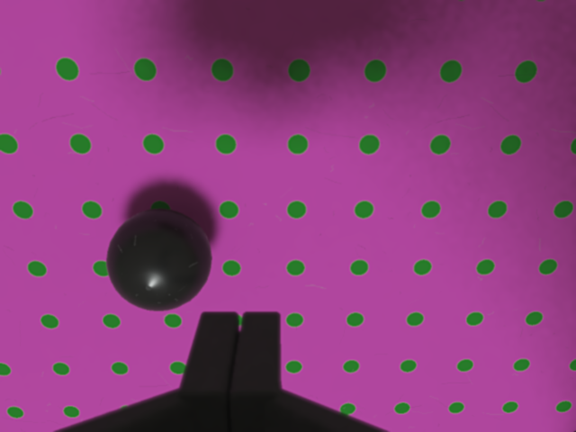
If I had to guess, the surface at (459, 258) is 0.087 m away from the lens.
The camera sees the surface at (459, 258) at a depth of 0.236 m.
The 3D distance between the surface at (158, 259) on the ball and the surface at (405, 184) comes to 0.11 m.
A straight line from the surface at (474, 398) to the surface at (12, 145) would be 0.263 m long.
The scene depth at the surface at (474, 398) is 0.275 m.
